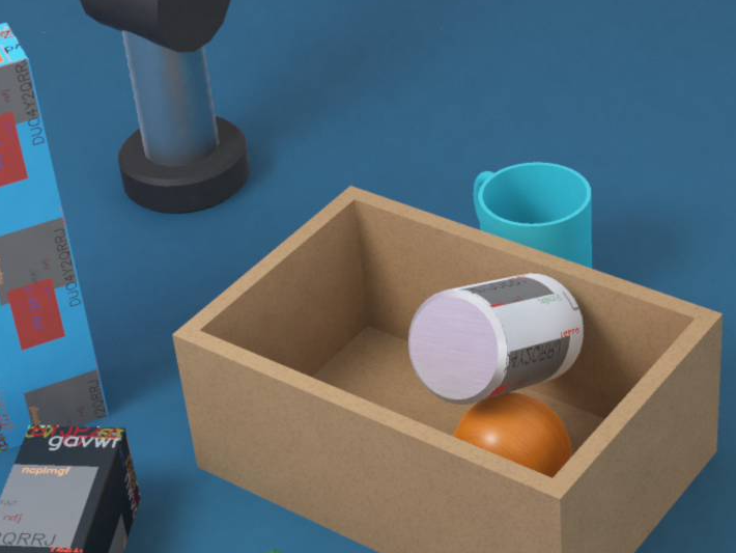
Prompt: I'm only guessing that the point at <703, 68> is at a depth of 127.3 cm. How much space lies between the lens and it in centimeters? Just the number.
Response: 165.5

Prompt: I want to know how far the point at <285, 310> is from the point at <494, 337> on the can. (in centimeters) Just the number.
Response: 20.3

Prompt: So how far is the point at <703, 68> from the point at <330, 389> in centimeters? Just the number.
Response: 64.9

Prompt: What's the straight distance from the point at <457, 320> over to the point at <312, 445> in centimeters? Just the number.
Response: 12.6

